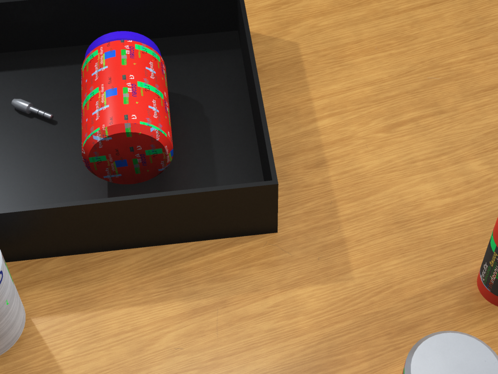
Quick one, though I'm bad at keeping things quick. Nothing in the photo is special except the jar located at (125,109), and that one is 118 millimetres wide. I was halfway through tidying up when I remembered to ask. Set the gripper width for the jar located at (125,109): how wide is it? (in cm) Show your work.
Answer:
Real span ≈ 11.8 cm (given)
So the width is 11.8 cm.
